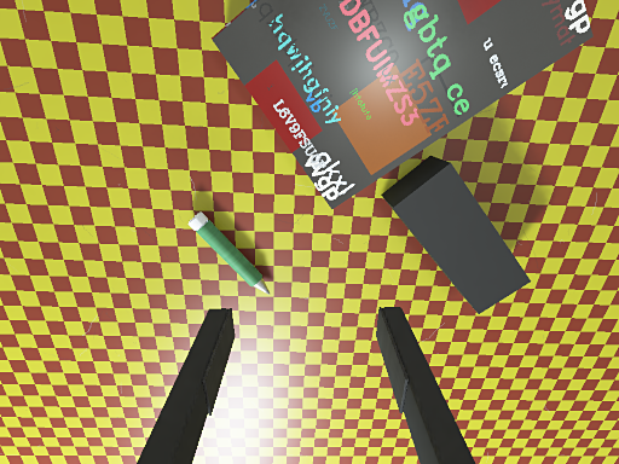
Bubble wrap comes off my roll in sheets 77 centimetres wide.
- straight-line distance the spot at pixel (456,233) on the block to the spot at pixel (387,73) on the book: 11.4 centimetres
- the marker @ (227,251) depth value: 23 centimetres
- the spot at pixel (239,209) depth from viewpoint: 23 centimetres
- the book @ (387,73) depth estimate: 17 centimetres
